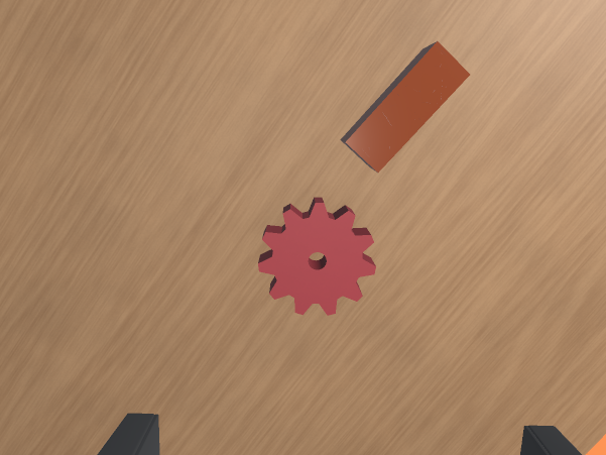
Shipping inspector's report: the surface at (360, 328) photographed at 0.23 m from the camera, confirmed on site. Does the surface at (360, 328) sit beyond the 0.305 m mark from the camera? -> no
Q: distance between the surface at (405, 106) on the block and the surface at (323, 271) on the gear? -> 0.077 m
